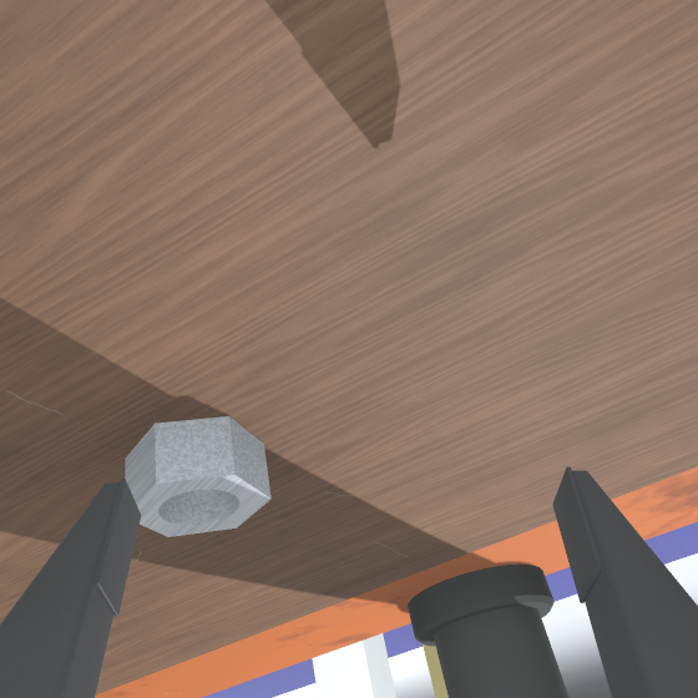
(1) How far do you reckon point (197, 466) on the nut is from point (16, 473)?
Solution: 6.2 cm
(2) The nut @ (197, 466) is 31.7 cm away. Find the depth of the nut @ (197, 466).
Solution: 31.7 cm
